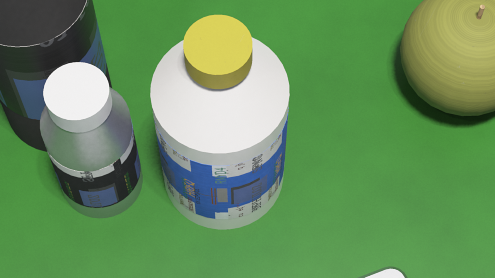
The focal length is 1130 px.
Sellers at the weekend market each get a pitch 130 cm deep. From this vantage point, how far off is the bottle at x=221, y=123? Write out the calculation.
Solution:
True size ≈ 6.2 cm
Opposite edges: (154, 122), (287, 122)
Size in the image = 287 − 154 = 133 px
Depth = focal length × true size / size in the image = 1130 × 6.2 / 133 = 52.7 cm
